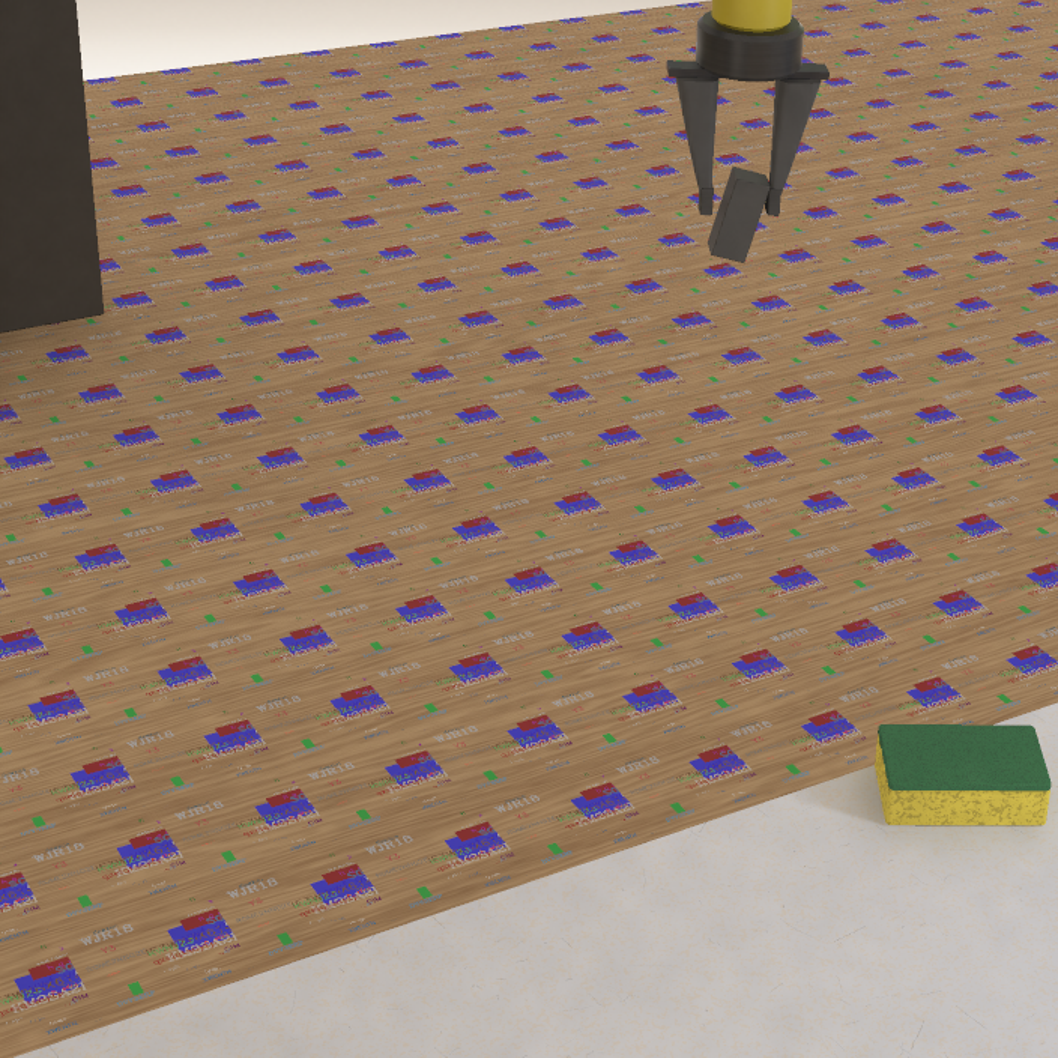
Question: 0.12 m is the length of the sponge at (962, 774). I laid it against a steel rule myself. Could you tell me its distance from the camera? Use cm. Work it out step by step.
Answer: Real size ~ 12.0 cm (your figure)
Opposite edges: (876, 774), (1048, 774)
Size in the image = 1048 - 876 = 172 px
Focal length ~ 2270 px
Depth = focal length * real size / size in the image = 2270 * 12.0 / 172 = 158.4 cm
